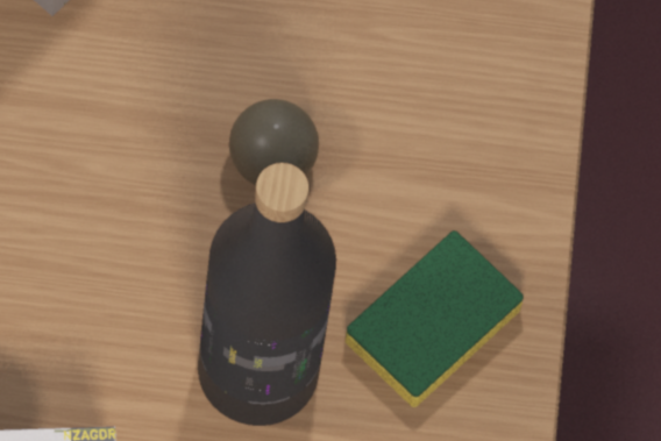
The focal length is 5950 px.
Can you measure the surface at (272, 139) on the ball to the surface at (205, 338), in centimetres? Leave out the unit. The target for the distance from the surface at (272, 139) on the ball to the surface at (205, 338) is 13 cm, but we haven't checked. 15
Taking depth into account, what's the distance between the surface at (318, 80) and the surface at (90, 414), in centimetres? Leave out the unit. 27
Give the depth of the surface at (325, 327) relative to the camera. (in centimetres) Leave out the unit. 360
